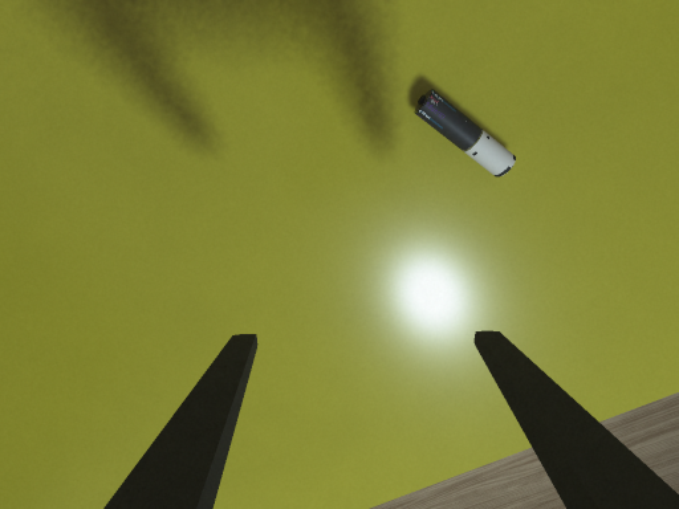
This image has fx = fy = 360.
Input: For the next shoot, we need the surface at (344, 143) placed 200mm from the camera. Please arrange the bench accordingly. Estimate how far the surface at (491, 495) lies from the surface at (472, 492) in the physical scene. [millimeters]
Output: My estimate is 88mm.
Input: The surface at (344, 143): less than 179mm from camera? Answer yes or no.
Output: Yes.
